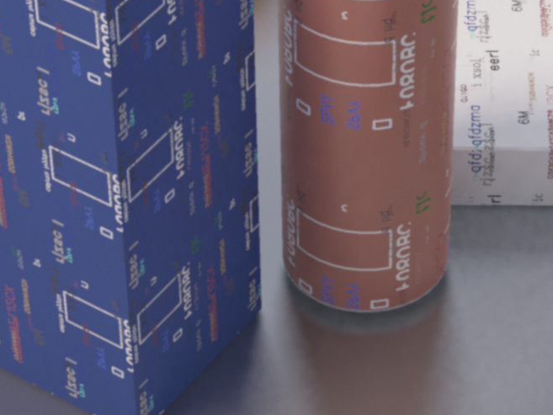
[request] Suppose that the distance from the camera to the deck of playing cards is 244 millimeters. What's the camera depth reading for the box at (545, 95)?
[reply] 895 millimeters
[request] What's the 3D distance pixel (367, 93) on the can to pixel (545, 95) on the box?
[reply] 120 millimeters
